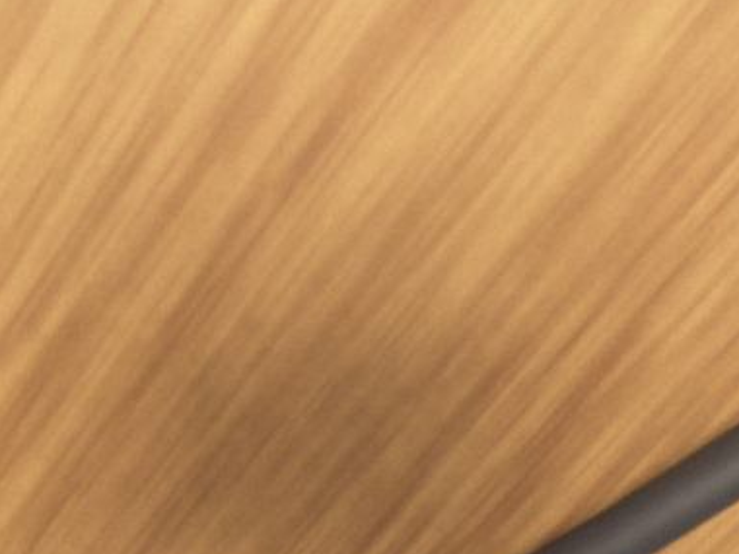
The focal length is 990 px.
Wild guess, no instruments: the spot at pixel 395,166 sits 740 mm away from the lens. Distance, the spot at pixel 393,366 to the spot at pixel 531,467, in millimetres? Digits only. 18
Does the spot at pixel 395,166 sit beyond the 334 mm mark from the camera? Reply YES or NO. NO
